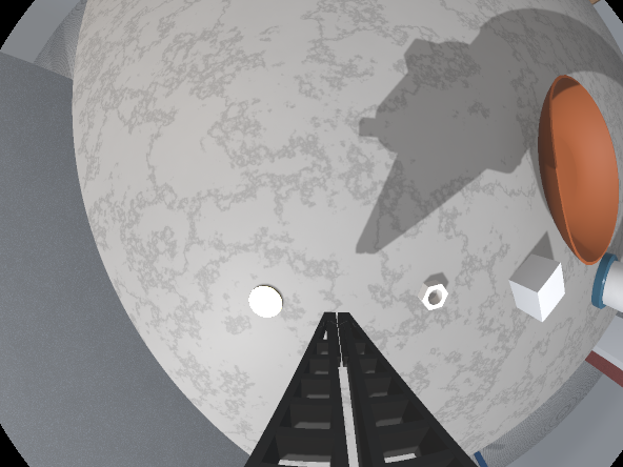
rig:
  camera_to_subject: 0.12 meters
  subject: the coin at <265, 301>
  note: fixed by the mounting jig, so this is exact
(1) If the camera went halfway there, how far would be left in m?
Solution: 0.06 meters
